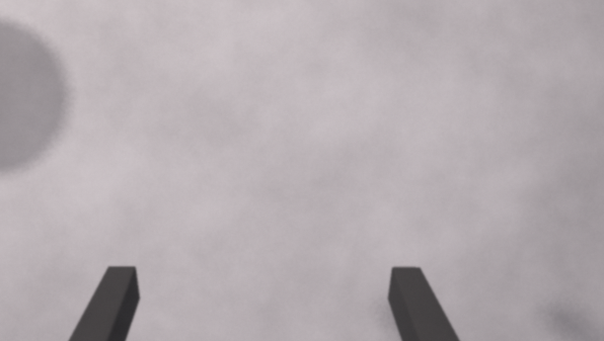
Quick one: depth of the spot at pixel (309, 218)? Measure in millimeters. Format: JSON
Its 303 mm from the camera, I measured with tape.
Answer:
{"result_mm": 303}
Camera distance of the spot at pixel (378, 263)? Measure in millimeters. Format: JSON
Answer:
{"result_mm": 307}
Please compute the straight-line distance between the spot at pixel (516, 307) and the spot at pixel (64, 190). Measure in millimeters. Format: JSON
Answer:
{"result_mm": 277}
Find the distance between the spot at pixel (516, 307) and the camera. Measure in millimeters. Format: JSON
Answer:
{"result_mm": 315}
